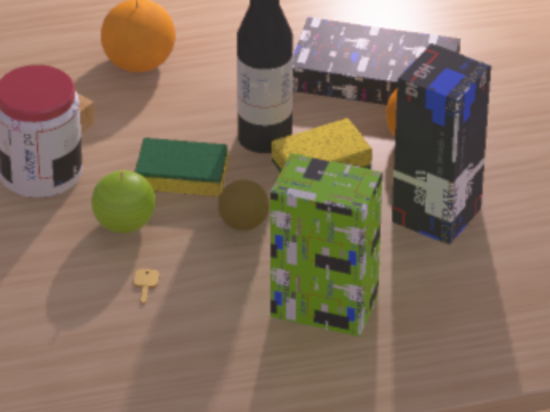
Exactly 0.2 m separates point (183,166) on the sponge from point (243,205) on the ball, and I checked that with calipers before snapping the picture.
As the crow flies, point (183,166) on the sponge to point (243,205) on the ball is 0.2 m.
